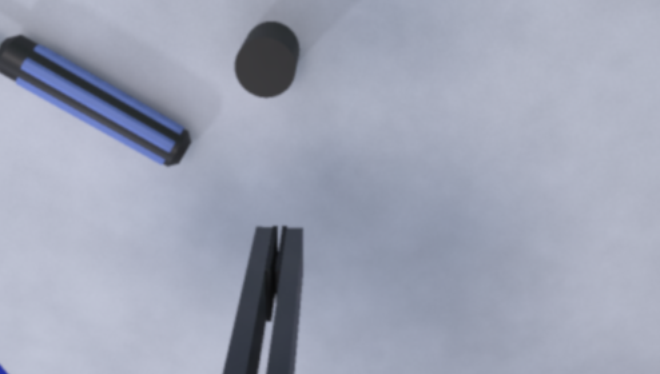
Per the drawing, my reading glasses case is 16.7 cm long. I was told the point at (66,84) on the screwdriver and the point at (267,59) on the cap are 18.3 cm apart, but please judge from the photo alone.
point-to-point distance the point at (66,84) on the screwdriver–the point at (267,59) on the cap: 7.2 cm
